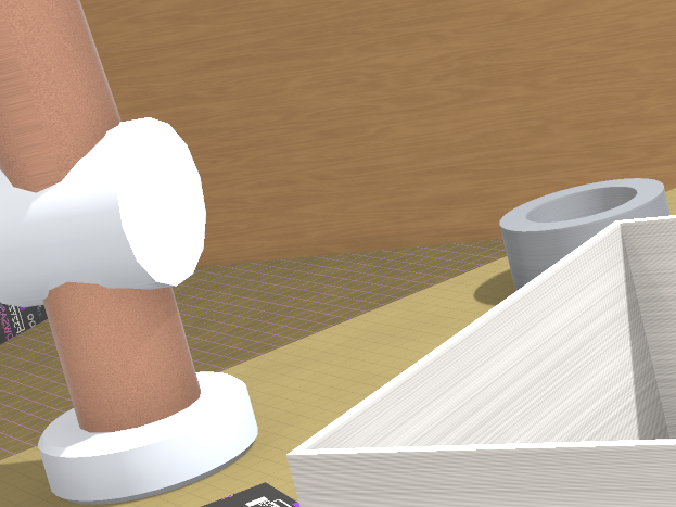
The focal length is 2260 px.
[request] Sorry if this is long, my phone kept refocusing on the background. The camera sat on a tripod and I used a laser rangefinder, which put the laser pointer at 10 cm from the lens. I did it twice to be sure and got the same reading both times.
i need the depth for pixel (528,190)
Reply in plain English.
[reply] It's roughly 484.6 cm from the lens.
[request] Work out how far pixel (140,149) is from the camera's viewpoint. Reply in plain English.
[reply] About 127.7 cm from the camera.
